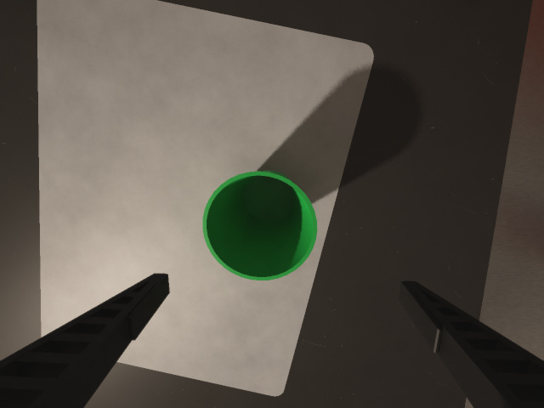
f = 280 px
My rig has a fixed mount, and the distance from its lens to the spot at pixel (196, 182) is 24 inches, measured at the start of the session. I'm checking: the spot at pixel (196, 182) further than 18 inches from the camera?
Yep
